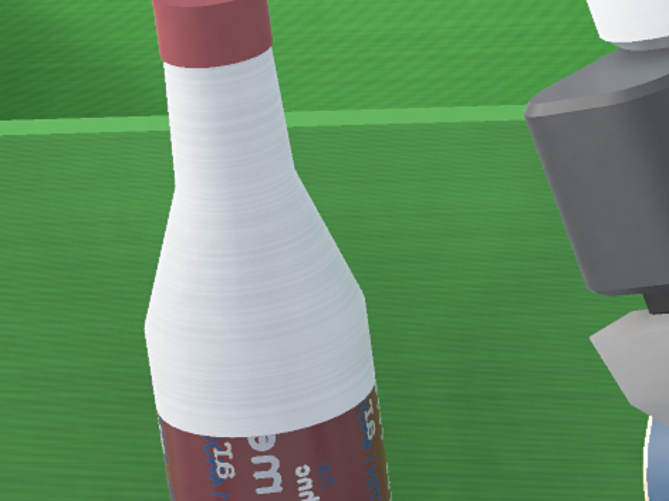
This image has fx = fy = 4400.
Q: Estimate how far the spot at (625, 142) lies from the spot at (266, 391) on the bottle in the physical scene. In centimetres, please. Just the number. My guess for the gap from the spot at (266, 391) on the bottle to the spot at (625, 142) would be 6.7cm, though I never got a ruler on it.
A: 33.9
